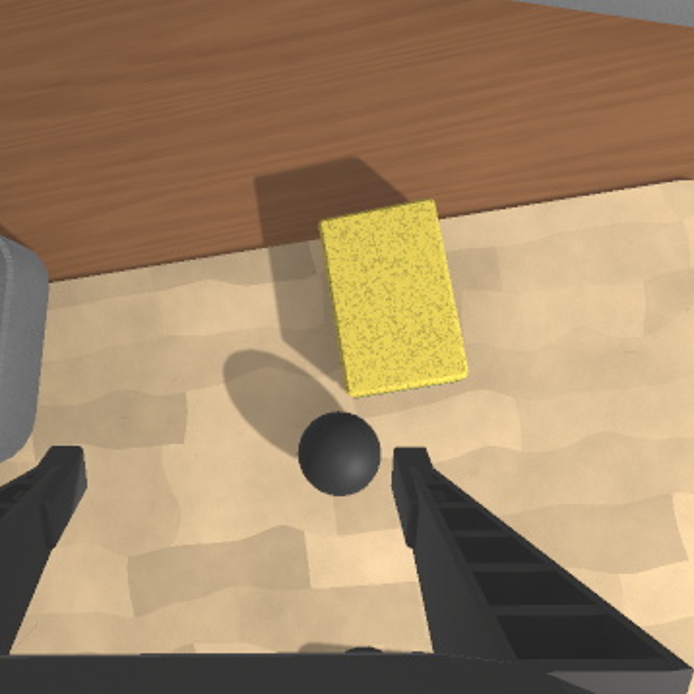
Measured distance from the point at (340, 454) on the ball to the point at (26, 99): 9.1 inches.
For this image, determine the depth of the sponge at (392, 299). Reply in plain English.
The camera sees the sponge at (392, 299) at a depth of 9.4 inches.
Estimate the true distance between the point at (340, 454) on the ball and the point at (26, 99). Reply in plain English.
The straight-line distance between the point at (340, 454) on the ball and the point at (26, 99) is 9.1 inches.
